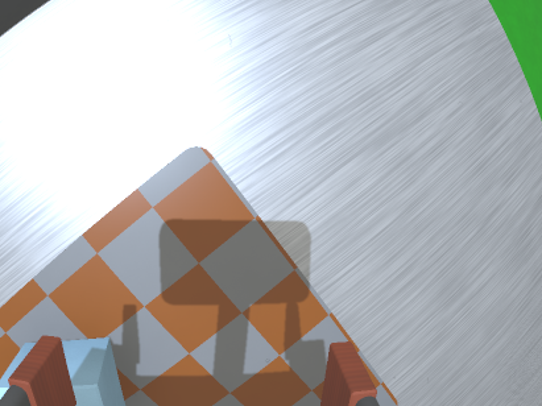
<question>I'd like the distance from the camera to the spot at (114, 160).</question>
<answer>19.4 cm</answer>
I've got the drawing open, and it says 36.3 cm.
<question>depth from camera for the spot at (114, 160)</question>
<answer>36.3 cm</answer>
